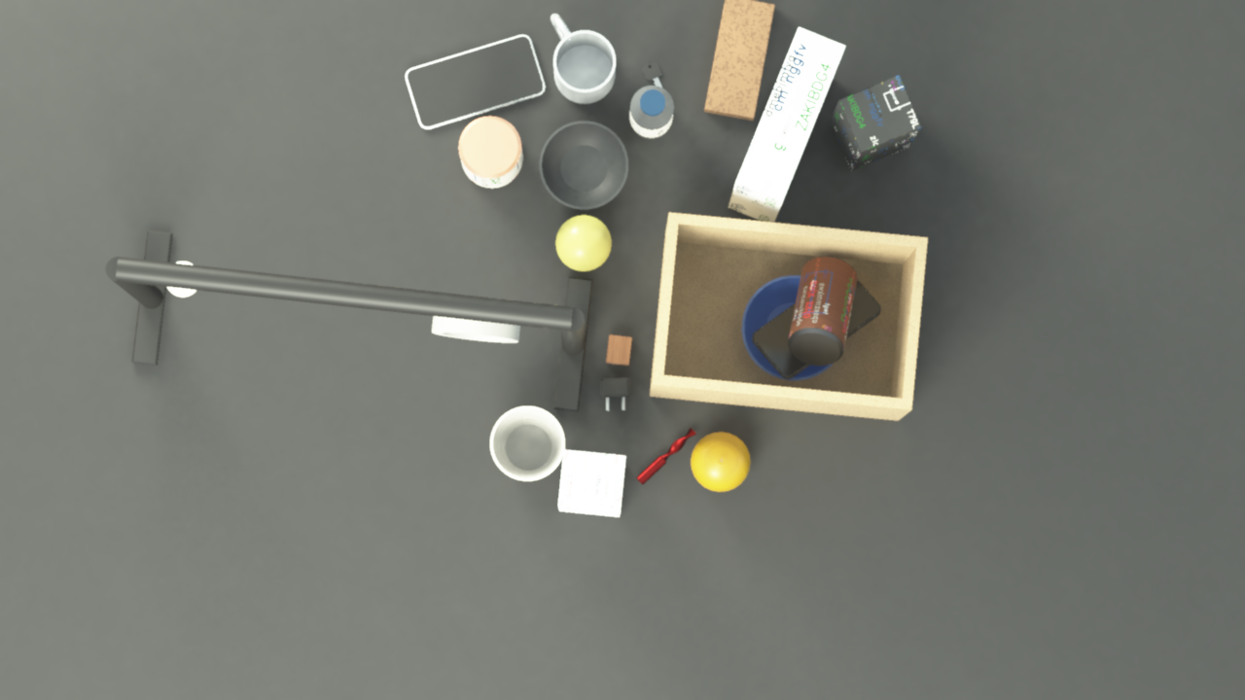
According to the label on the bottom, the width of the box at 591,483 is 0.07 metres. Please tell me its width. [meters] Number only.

0.07

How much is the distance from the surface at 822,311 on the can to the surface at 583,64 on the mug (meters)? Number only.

0.45

